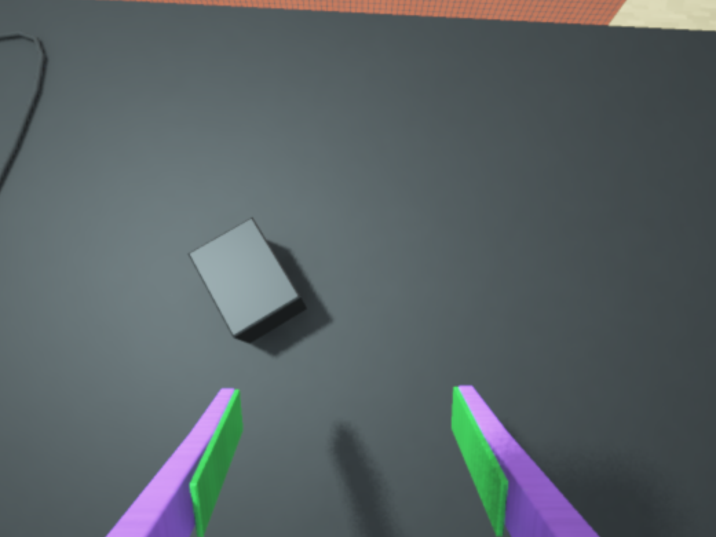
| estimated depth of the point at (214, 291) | 168mm |
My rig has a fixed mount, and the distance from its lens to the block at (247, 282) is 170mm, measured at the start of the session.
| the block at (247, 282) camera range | 170mm |
